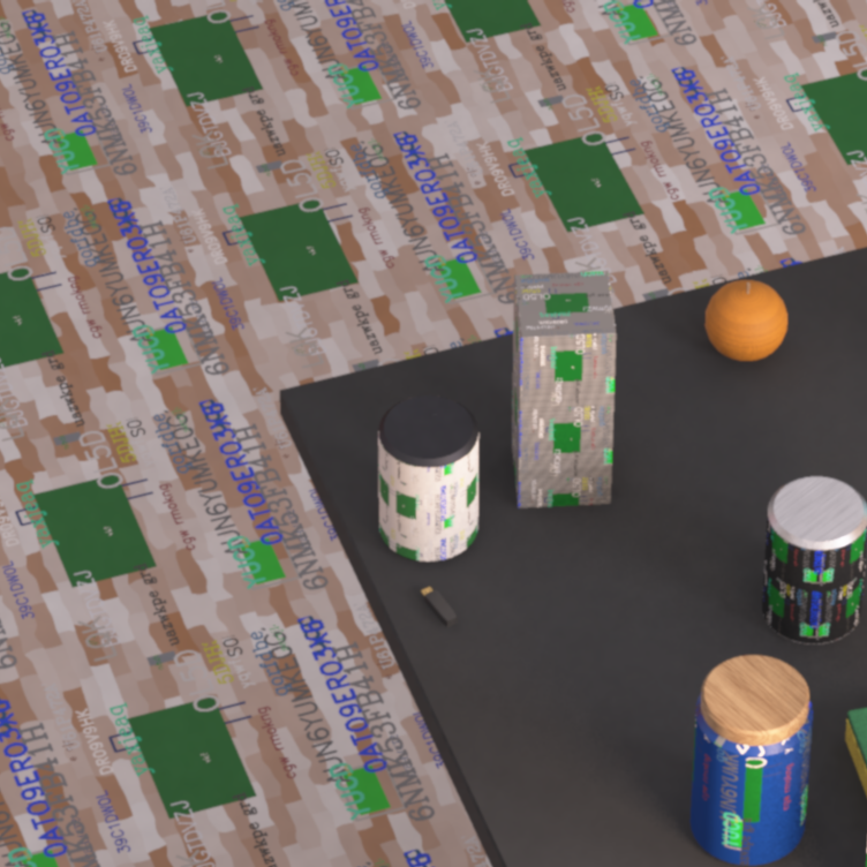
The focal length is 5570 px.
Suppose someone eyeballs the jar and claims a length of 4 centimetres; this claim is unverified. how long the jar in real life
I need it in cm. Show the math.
Depth ≈ 393.4 cm
Opposite edges: (746, 864), (757, 655)
Size in the image = √((757 − 746)² + (864 − 655)²) = 209 px
Actual size = depth × size in the image / focal length = 393.4 × 209 / 5570 = 14.8 cm
